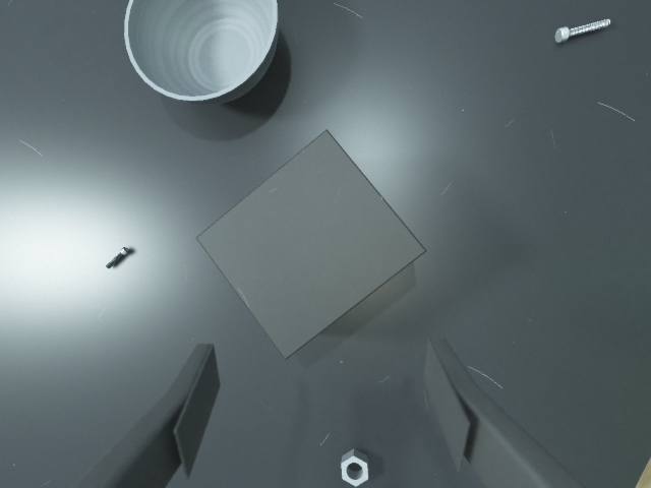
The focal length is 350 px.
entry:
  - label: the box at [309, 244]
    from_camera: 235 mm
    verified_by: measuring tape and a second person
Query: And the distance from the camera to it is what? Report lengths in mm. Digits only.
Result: 235
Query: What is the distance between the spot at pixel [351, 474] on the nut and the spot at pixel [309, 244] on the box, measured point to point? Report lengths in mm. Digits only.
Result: 213
